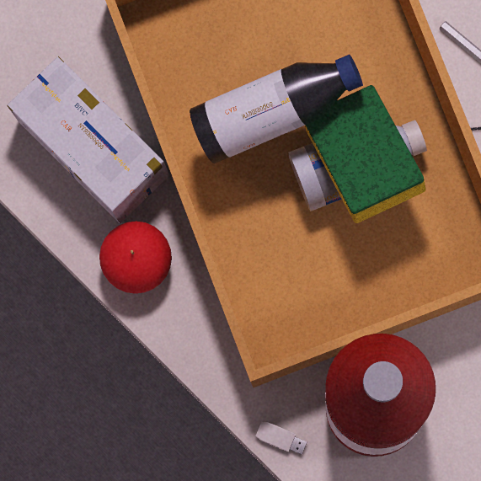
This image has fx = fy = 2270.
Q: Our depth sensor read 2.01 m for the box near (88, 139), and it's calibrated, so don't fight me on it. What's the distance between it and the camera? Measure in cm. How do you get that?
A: Depth ≈ 201.0 cm (as stated)
So the depth is 201.0 cm.
